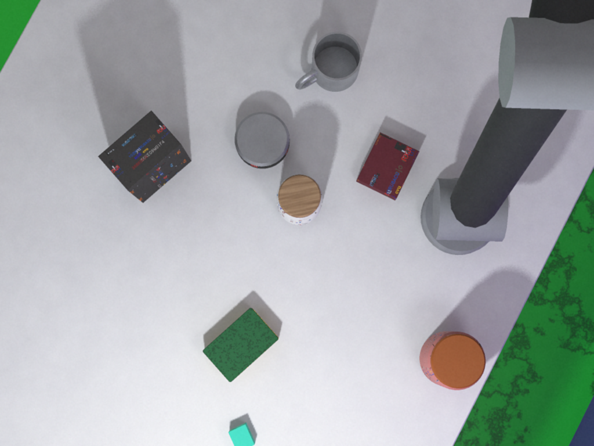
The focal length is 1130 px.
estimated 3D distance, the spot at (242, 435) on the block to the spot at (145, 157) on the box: 0.44 meters
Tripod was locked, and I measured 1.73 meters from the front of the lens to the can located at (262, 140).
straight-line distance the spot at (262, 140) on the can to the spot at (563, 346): 1.07 meters
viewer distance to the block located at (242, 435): 1.69 meters
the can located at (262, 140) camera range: 1.73 meters
